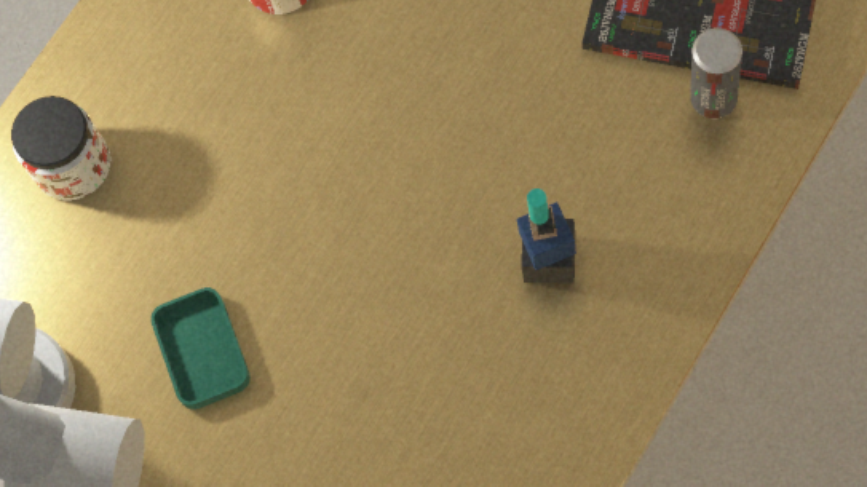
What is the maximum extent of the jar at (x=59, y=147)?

0.12 m

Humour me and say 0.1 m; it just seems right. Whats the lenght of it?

0.12 m

